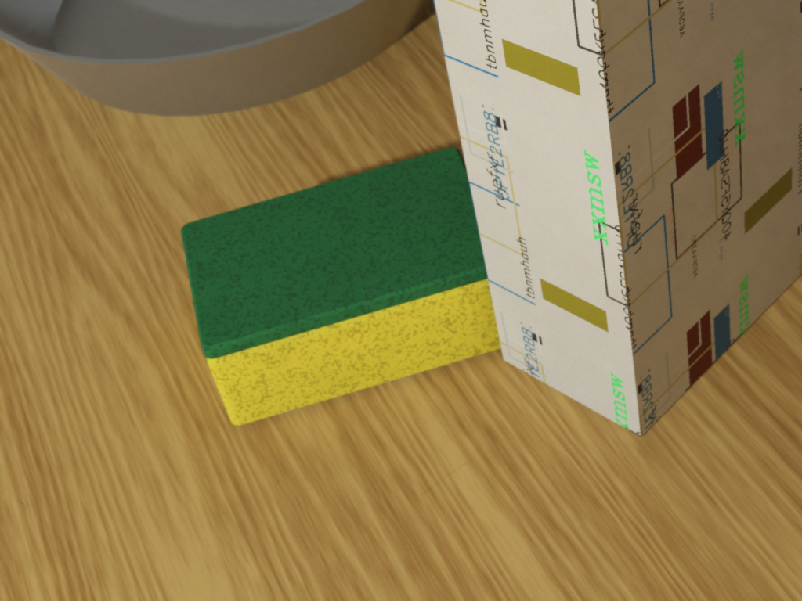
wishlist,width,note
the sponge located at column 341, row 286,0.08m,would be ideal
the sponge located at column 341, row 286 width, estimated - 0.09m
